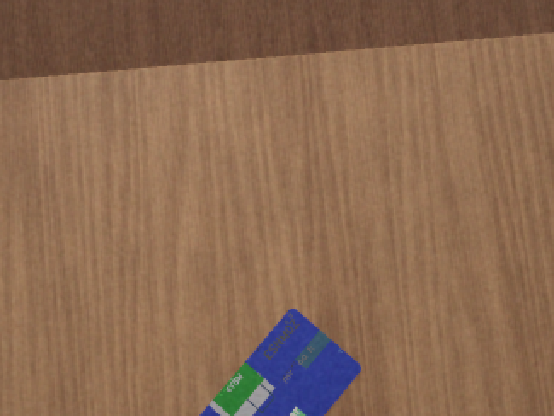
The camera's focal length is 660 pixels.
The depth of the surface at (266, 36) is 41.4 inches.
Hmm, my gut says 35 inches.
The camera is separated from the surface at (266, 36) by 41.4 inches.
